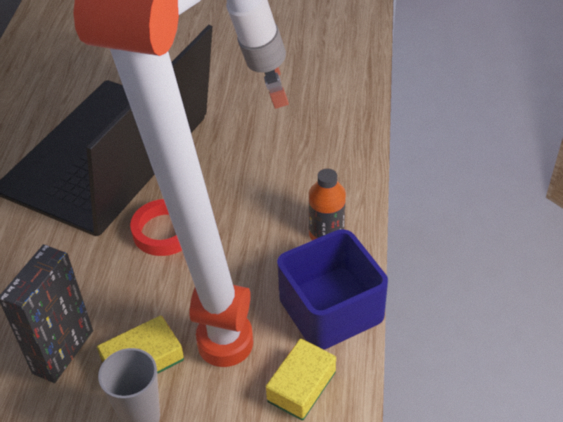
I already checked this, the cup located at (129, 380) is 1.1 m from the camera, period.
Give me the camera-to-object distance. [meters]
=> 1.1 m
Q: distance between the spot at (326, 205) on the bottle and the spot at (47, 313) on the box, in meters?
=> 0.424 m
